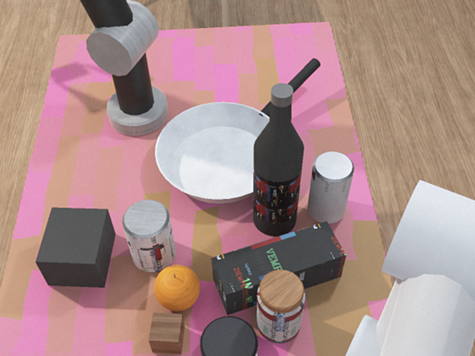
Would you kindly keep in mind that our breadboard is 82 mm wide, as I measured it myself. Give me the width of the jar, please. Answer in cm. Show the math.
Distance from the camera ≈ 81.6 cm
Endpoints: (257, 306), (303, 306)
Span in the image = 303 - 257 = 46 px
Focal length ≈ 580 px
Actual span = distance from the camera * span in the image / focal length = 81.6 * 46 / 580 = 6.5 cm
